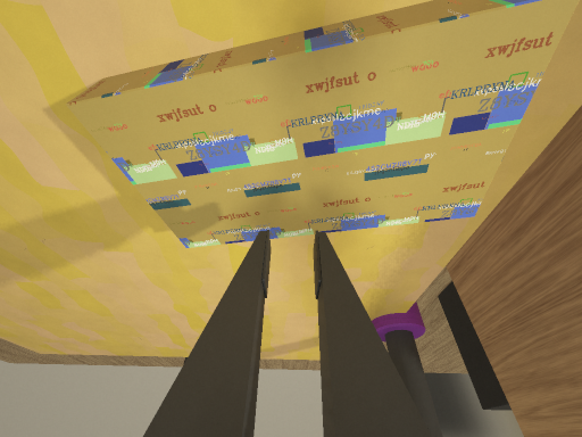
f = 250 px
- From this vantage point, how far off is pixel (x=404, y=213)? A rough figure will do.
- About 19 cm.
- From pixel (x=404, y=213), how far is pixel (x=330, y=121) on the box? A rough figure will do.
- About 10 cm.
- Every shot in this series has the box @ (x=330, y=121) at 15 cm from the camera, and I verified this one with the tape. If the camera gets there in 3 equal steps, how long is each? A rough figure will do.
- 5 cm.
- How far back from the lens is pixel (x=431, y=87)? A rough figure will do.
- About 14 cm.
